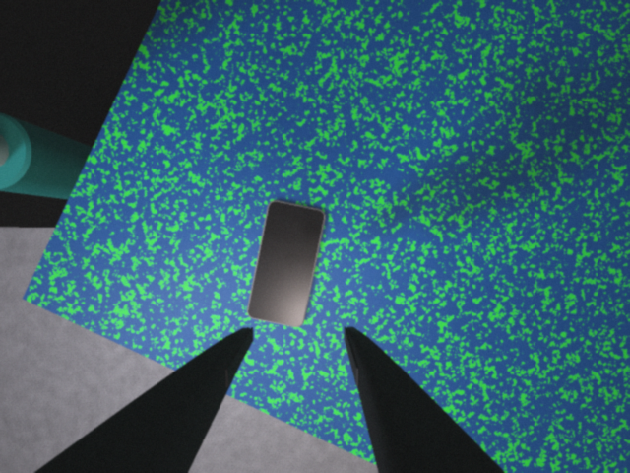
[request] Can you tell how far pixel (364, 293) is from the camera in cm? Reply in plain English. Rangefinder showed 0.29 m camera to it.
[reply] I'll go with the given 29 cm.
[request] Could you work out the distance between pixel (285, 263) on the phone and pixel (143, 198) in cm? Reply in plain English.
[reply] 19.9 cm
